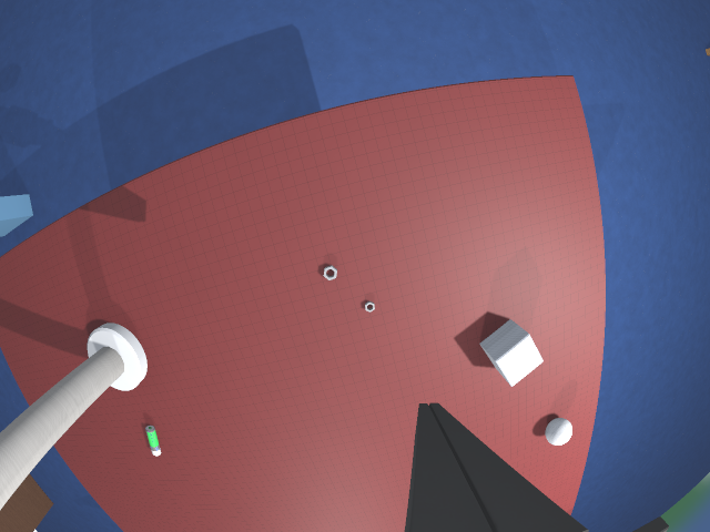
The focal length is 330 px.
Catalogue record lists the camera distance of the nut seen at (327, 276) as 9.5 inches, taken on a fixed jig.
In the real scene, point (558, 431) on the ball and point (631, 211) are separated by 40.9 inches, point to point.
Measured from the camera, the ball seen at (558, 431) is 10.6 inches away.
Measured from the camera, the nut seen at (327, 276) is 9.5 inches away.
